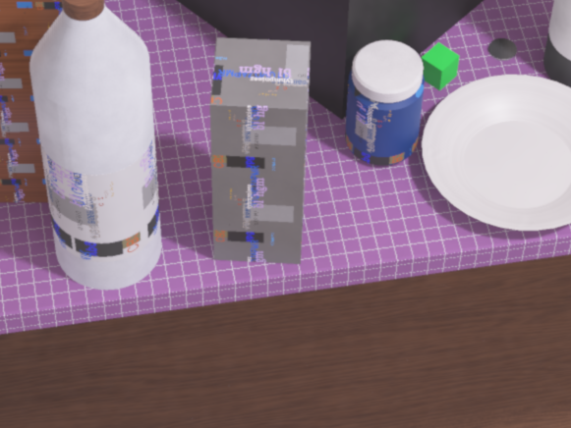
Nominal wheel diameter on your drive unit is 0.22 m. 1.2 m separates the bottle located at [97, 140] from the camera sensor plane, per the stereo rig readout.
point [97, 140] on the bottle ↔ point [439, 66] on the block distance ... 0.3 m
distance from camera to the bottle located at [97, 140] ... 1.2 m
